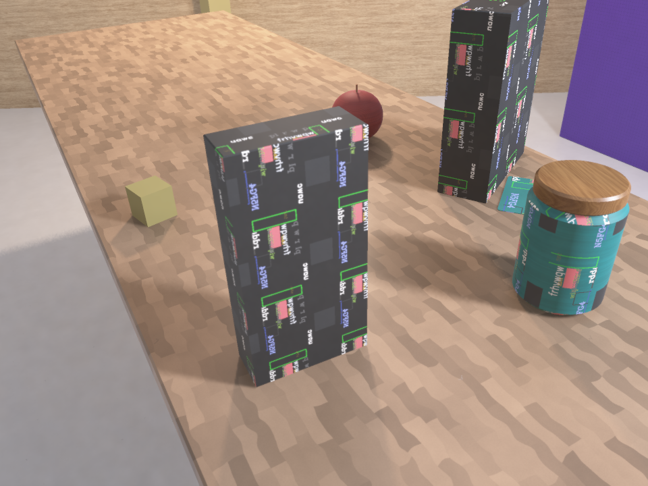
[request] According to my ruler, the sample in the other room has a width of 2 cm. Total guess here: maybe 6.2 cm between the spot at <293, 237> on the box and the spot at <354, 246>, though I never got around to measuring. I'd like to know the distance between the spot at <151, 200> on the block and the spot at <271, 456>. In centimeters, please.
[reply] 33.5
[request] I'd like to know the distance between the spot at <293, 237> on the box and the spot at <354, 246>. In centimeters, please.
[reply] 4.9
